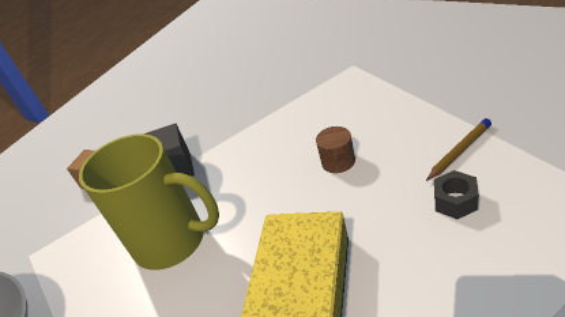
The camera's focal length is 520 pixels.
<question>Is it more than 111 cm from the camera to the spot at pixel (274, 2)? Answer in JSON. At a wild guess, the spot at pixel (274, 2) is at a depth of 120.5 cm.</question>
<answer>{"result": false}</answer>
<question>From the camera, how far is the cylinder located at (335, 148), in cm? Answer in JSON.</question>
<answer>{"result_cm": 52}</answer>
